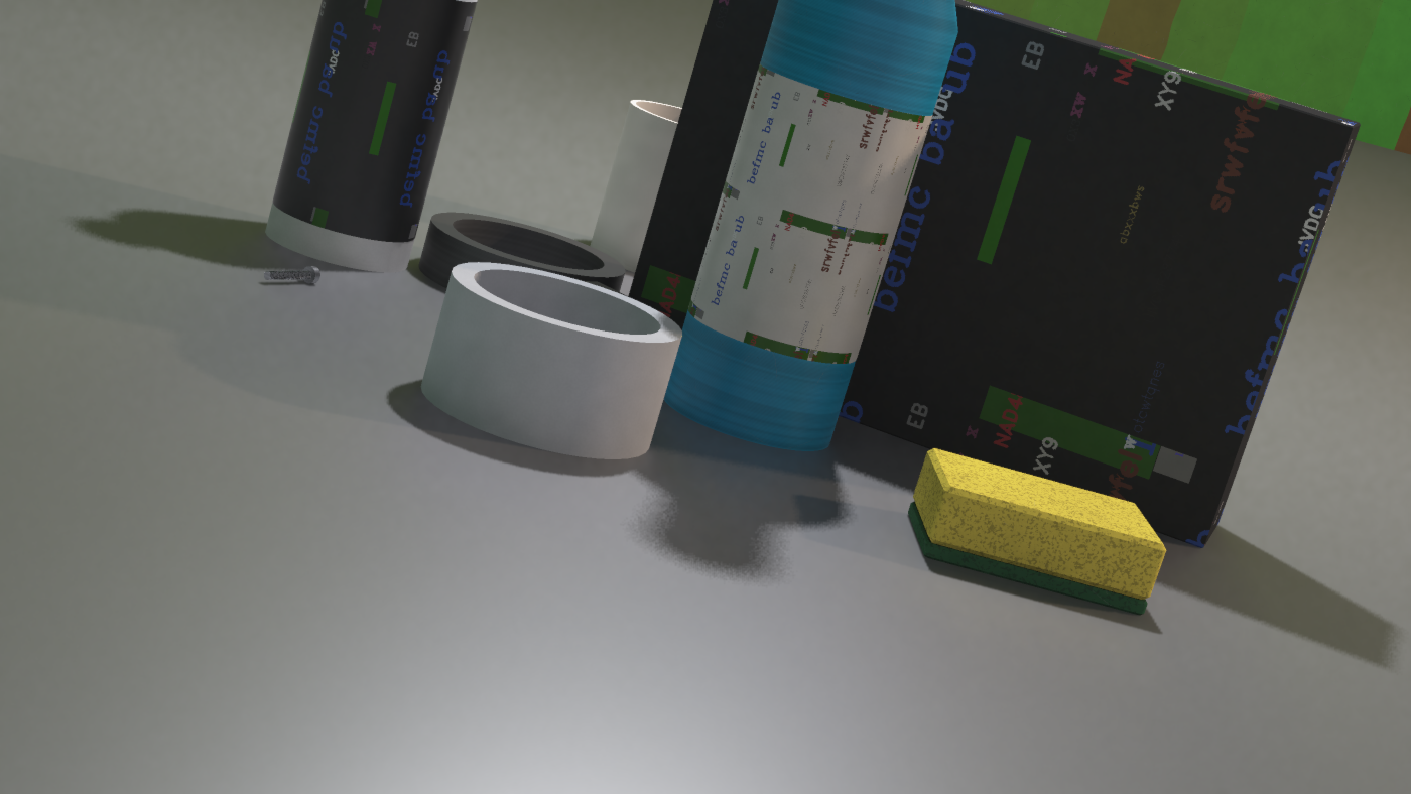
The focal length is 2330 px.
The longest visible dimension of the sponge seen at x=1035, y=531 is 3.9 inches.
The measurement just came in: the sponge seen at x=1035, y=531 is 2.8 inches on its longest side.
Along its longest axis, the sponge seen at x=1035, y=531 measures 2.8 inches.
